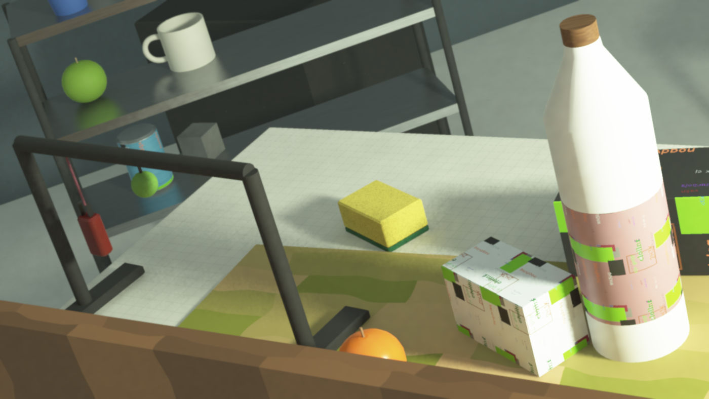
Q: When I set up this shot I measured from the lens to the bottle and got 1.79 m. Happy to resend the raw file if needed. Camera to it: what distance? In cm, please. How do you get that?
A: Distance = 179.0 cm (as stated)
So the depth is 179.0 cm.
